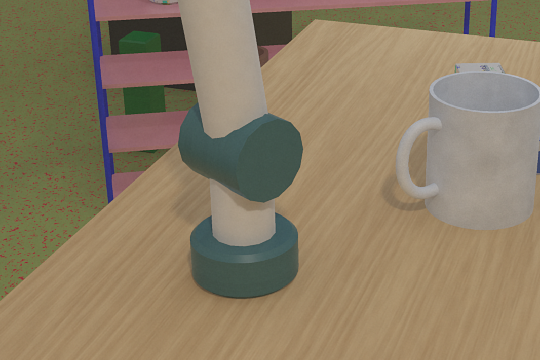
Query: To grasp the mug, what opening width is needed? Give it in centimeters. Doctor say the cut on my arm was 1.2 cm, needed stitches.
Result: 11.1
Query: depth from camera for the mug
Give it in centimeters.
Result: 79.7
